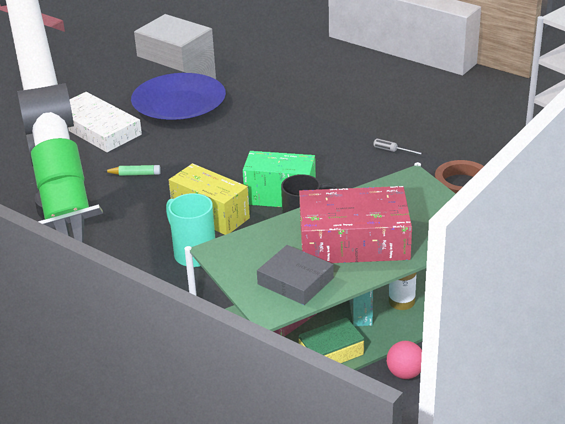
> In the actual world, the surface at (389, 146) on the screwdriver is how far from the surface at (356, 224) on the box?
0.57 m.
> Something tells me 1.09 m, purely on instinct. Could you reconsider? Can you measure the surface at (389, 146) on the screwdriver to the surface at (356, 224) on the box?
0.57 m.
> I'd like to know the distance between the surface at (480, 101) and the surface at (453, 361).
2.91 m.
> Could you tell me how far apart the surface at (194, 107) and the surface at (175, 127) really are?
0.08 m.
